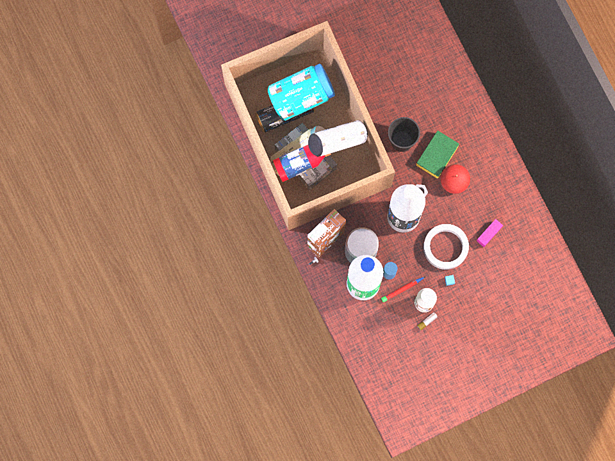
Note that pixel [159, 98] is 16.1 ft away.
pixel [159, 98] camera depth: 16.1 ft
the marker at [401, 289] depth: 13 ft
